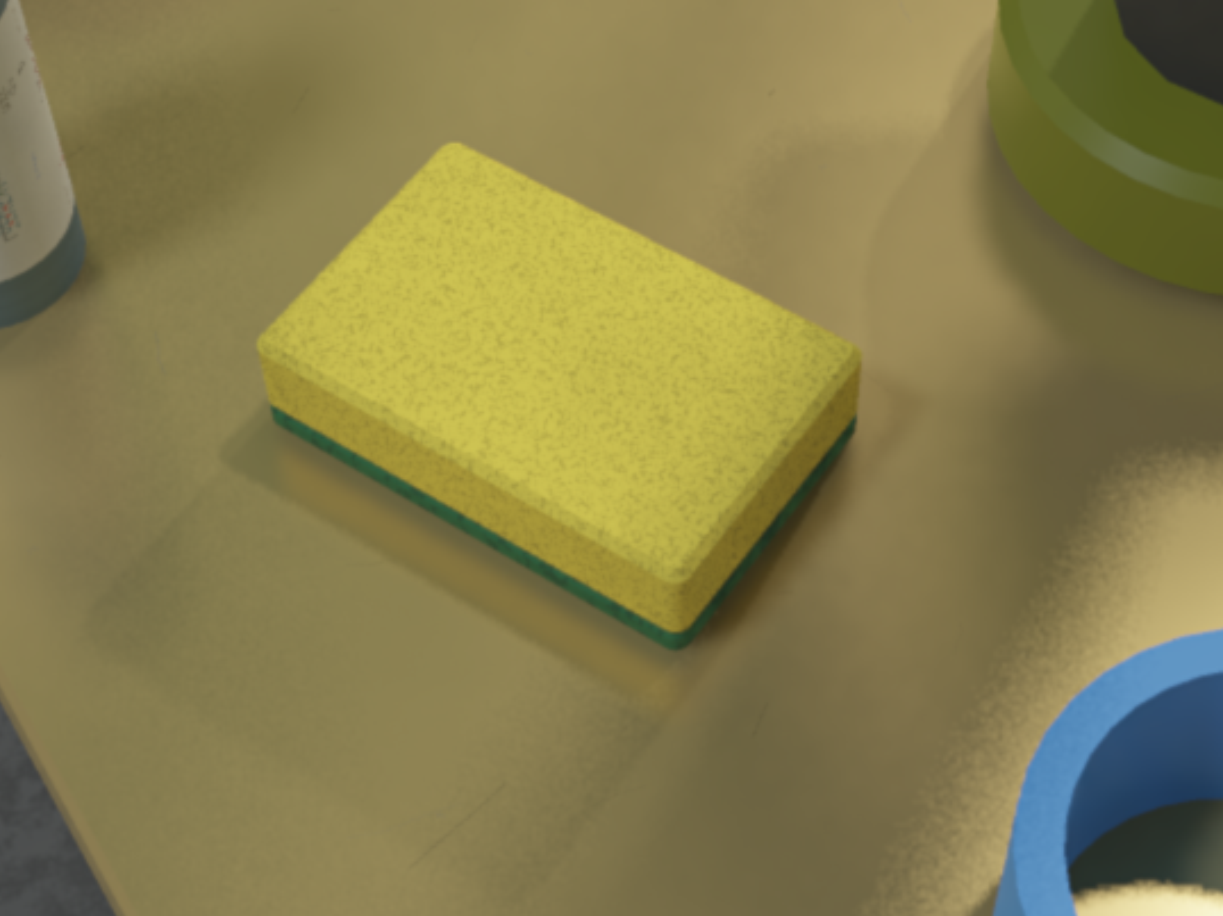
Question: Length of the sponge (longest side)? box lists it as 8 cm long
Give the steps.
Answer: Physical size ≈ 8.0 cm, as given
So the length is 8.0 cm.
